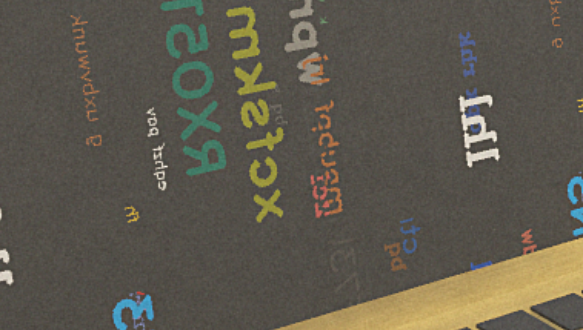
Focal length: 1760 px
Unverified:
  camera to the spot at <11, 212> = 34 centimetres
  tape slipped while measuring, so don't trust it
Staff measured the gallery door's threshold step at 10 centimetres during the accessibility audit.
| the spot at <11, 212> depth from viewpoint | 40 centimetres |
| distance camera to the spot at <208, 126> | 43 centimetres |
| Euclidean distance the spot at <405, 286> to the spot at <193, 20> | 9 centimetres |
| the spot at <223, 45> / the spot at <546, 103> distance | 11 centimetres |
